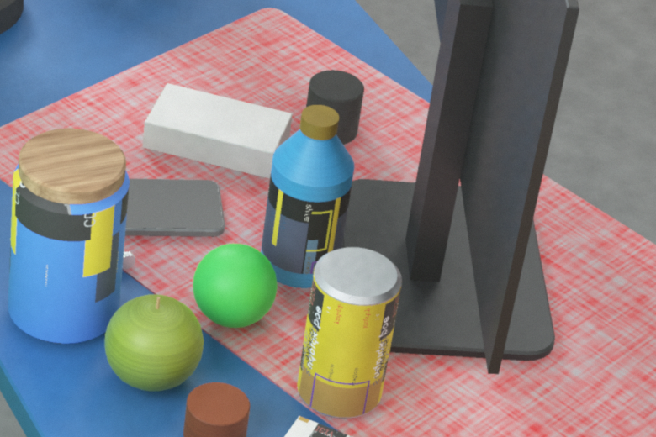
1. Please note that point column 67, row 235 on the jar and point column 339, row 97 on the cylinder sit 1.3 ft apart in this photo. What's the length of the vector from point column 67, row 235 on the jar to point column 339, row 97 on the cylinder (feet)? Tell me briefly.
It's 1.3 ft, as stated.
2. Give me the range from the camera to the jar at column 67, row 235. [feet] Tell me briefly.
The camera is 5.7 ft from the jar at column 67, row 235.
